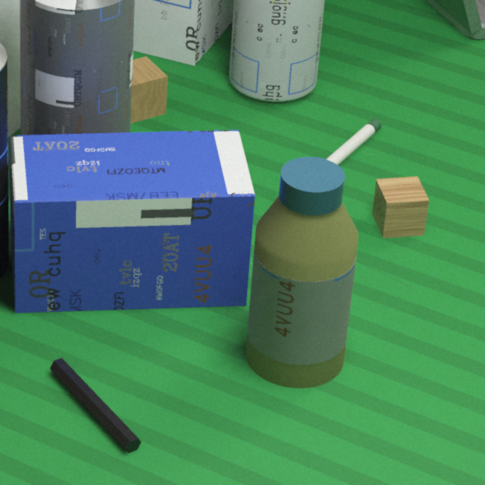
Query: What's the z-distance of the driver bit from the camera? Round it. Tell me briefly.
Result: 94 centimeters or so.
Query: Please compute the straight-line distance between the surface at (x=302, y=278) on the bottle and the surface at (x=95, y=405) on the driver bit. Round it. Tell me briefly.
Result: About 12 centimeters.
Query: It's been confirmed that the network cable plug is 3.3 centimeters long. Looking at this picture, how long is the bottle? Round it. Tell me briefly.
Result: Maybe 12 centimeters.
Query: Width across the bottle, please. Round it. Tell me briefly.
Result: About 5 centimeters.
